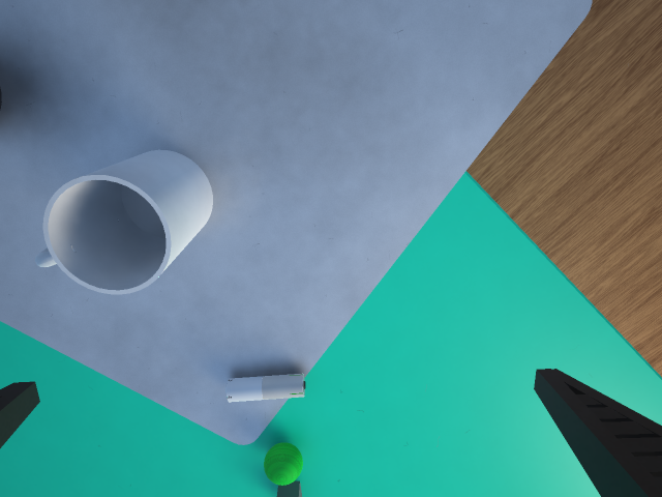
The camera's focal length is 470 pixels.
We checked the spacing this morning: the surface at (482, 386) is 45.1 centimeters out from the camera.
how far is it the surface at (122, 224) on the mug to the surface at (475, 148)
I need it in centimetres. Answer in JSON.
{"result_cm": 28.7}
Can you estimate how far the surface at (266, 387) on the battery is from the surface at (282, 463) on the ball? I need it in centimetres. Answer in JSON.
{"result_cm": 7.6}
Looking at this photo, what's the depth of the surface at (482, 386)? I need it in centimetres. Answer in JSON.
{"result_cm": 45.1}
